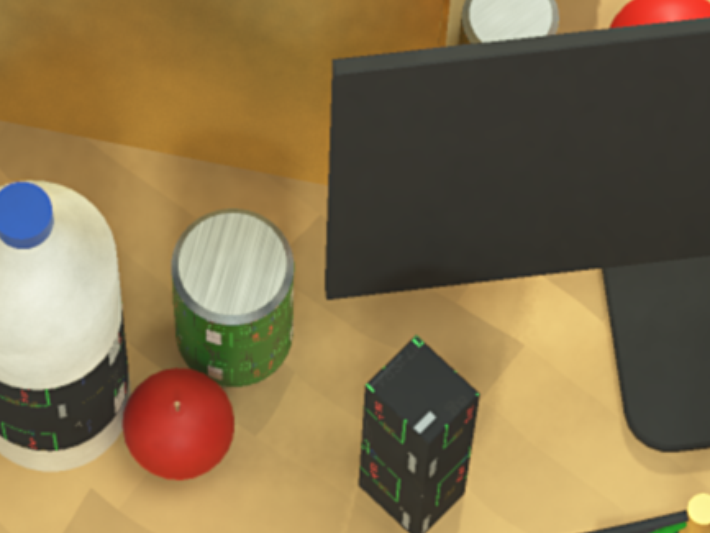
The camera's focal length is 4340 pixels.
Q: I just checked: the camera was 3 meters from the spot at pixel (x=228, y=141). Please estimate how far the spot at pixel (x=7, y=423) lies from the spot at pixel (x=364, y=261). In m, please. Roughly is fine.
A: 0.3
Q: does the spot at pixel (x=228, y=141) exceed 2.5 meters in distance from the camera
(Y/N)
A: Y
